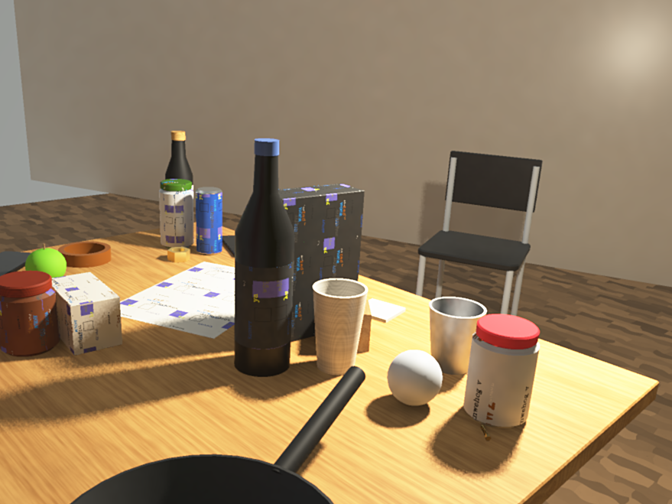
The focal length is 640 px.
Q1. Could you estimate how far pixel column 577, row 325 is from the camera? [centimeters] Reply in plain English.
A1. The range from the camera to pixel column 577, row 325 is 330.1cm.

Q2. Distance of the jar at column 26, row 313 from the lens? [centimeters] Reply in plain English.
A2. Measured from the camera, the jar at column 26, row 313 is 81.8cm away.

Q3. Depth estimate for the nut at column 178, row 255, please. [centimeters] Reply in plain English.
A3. In camera coordinates, the nut at column 178, row 255 has a depth of 124.8cm.

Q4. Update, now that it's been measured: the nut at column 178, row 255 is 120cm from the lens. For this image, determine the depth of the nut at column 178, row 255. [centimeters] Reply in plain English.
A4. The depth of the nut at column 178, row 255 is 120cm.

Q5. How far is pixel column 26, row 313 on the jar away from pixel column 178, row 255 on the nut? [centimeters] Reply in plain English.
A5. From pixel column 26, row 313 on the jar to pixel column 178, row 255 on the nut it is 42.9cm.

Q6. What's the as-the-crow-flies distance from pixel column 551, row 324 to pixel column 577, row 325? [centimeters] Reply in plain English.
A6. As the crow flies, pixel column 551, row 324 to pixel column 577, row 325 is 13.1cm.

